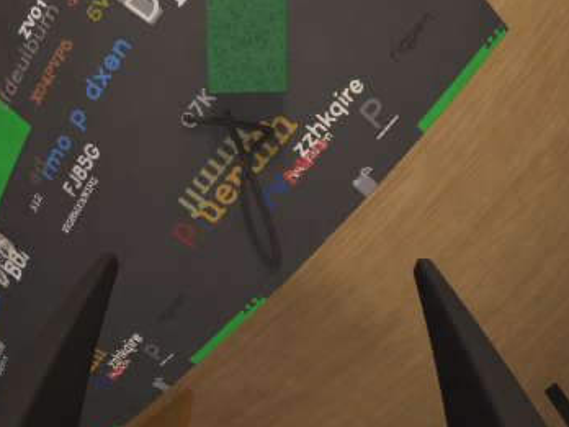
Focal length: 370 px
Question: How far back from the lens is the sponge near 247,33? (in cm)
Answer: approx. 26.1 cm

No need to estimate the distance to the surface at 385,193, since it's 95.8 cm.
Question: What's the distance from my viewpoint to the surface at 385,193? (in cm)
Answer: 95.8 cm

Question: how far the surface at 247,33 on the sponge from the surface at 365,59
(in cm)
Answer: approx. 10.5 cm

